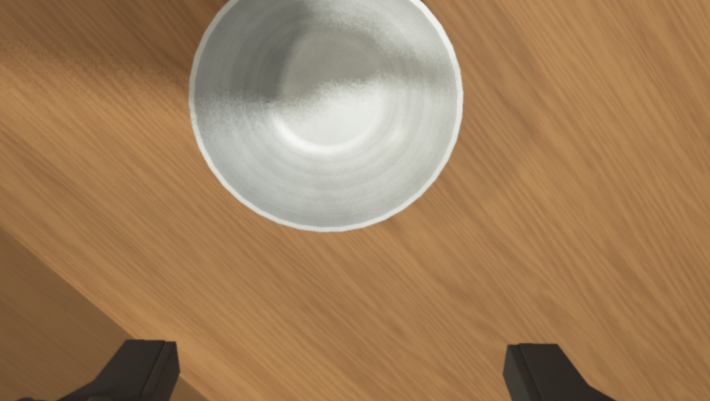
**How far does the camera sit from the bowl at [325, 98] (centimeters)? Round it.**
35

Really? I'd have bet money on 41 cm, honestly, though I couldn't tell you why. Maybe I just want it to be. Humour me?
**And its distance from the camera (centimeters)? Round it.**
35

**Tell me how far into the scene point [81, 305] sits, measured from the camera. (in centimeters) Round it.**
123

